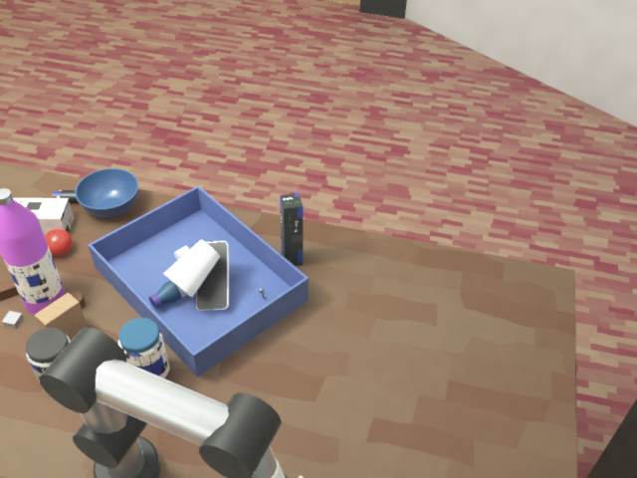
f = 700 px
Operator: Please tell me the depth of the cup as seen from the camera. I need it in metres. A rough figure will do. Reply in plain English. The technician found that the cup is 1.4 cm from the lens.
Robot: It looks closer to 1.4 metres, so I'd double-check that 1.4 cm.
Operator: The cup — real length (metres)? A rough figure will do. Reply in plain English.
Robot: I'd say 0.1 metres.
